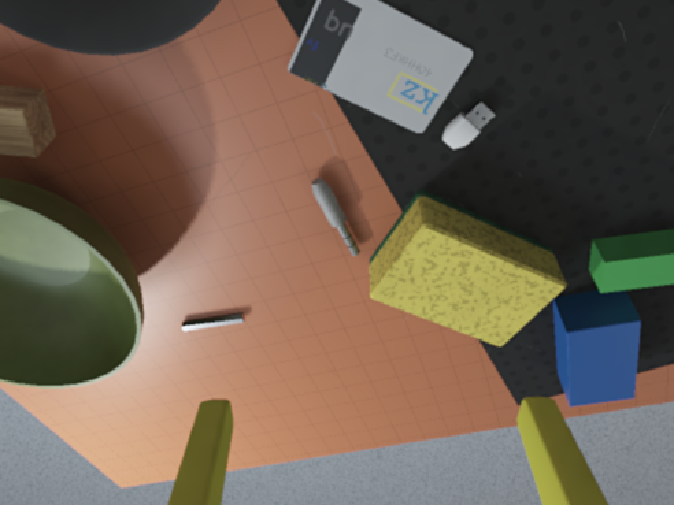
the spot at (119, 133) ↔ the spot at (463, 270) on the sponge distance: 8.9 inches
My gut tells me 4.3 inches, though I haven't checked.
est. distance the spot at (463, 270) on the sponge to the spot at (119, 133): 8.9 inches
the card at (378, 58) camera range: 11.5 inches
